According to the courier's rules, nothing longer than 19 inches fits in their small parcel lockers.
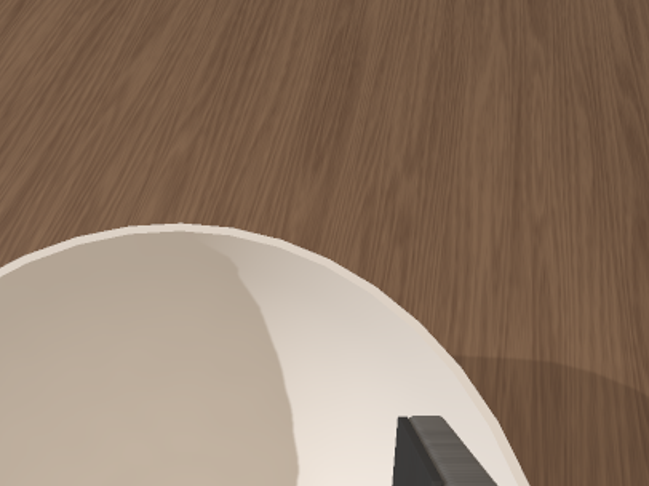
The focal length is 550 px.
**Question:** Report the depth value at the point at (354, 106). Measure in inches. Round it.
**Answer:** 13 inches

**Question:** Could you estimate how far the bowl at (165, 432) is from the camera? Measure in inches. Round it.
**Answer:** 8 inches

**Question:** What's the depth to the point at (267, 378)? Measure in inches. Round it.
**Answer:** 8 inches

